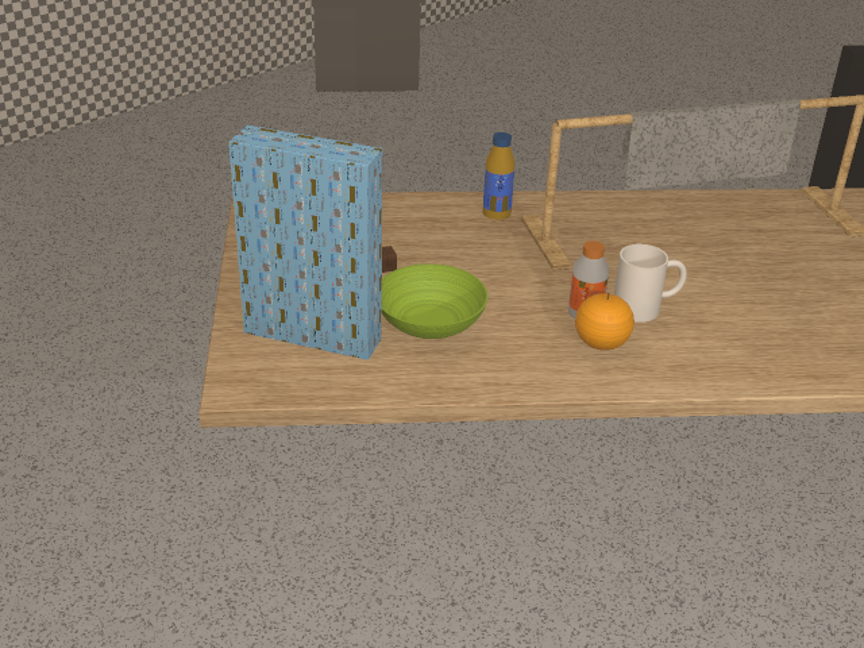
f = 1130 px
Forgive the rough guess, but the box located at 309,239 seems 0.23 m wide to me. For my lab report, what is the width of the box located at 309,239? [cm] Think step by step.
Distance from the camera ≈ 150.2 cm
Opposite edges: (236, 243), (381, 243)
Size in pixels = 381 − 236 = 145 px
Actual size = distance from the camera × size in pixels ÷ focal length = 150.2 × 145 ÷ 1130 = 19.3 cm
